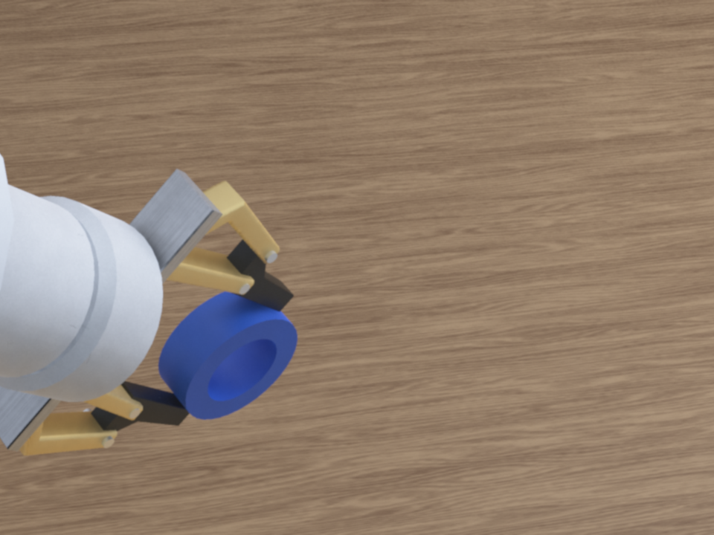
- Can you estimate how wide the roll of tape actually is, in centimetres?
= 4.9
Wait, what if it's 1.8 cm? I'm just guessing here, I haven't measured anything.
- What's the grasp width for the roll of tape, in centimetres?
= 4.9
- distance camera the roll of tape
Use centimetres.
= 49.7
